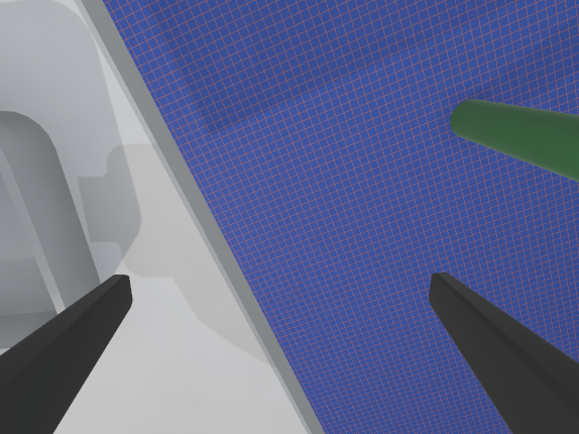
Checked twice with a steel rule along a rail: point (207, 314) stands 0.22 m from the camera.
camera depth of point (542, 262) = 1.063 m.
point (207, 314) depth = 0.22 m.
